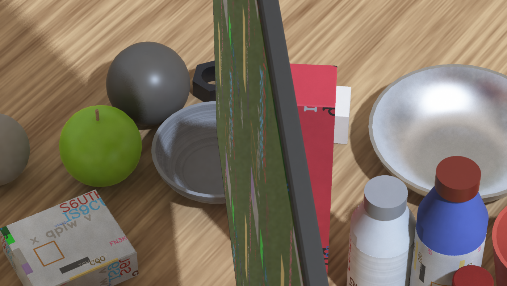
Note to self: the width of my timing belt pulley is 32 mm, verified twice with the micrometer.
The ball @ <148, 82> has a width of 66 mm.
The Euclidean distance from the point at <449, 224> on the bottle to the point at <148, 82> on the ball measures 289 mm.
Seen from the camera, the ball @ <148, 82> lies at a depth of 1291 mm.
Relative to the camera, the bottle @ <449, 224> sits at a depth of 1124 mm.
